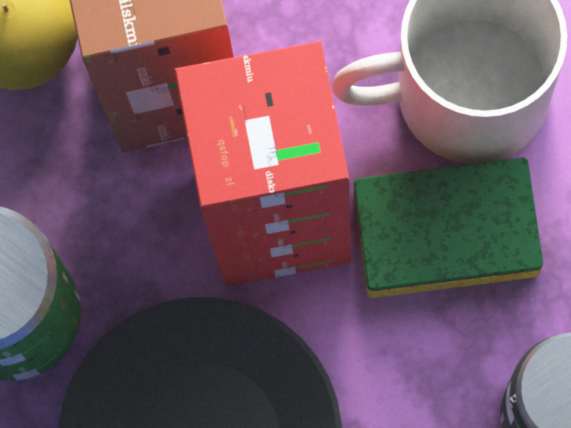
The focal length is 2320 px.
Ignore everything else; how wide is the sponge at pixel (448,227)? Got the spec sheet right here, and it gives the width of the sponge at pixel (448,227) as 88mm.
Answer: 88mm
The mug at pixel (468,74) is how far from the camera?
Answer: approx. 1744mm
